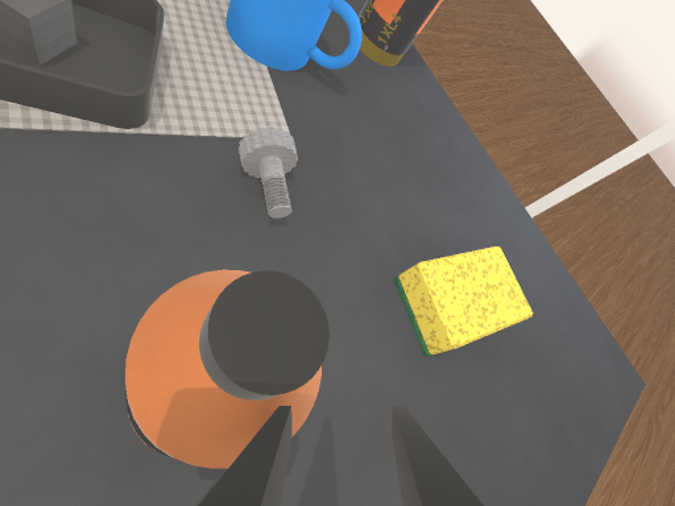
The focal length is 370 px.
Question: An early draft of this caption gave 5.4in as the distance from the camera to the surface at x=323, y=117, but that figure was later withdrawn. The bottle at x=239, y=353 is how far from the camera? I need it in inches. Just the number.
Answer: 3.3

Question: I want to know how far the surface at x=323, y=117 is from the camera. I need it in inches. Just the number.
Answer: 12.8

